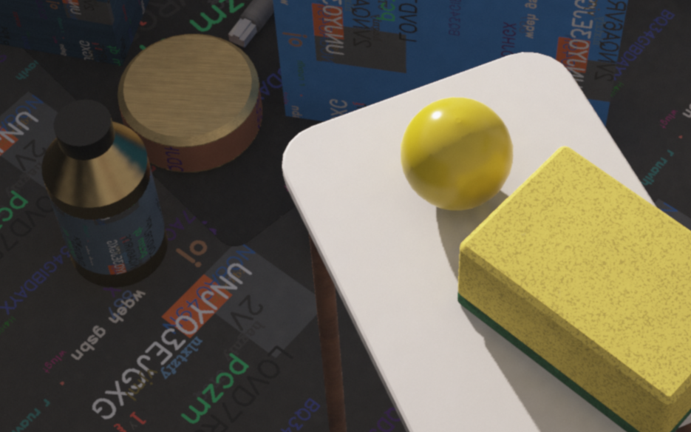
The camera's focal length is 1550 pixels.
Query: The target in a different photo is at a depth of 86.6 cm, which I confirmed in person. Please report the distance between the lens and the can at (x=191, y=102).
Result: 92.5 cm
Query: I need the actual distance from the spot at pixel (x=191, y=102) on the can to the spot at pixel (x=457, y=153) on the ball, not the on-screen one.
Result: 38.6 cm
